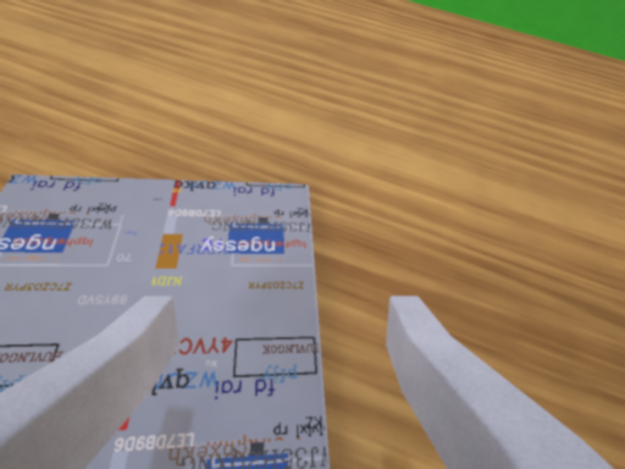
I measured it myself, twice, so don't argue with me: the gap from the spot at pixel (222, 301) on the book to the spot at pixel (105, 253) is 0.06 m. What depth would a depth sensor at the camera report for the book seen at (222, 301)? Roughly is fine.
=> About 0.15 m.
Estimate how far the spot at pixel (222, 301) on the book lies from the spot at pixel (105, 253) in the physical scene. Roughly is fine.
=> 0.06 m.
